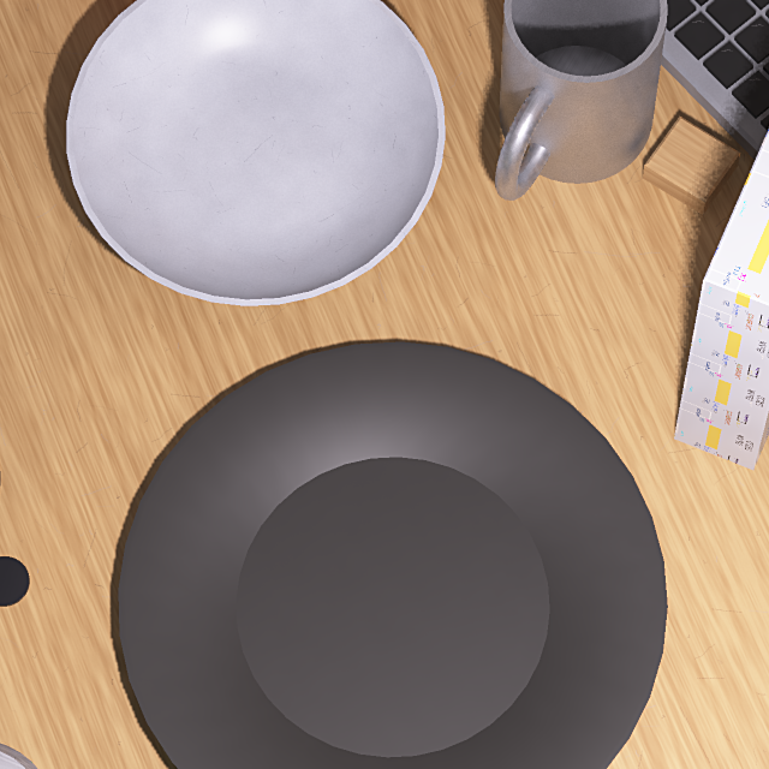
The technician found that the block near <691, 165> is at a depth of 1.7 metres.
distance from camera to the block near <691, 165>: 1.7 metres
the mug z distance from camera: 1.6 metres
